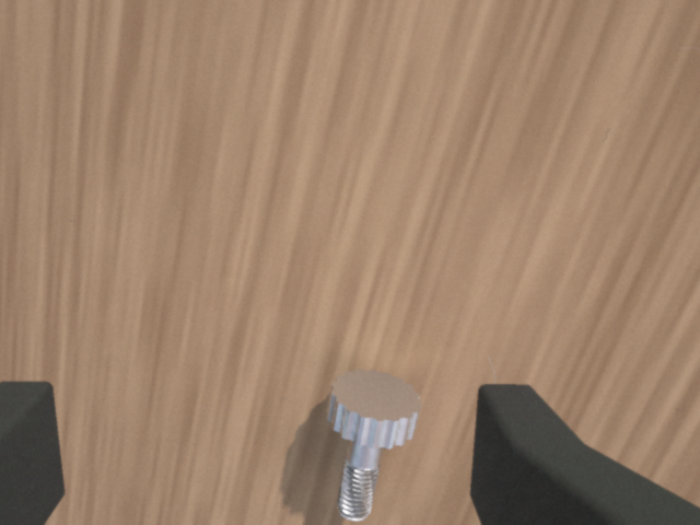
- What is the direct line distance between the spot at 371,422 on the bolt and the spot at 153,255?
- Close to 7.7 centimeters.
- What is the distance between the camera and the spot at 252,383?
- 18.1 centimeters, roughly.
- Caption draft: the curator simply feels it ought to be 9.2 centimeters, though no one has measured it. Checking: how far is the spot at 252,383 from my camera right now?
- I'd say 18.1 centimeters.
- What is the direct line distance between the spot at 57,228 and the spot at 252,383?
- About 7.3 centimeters apart.
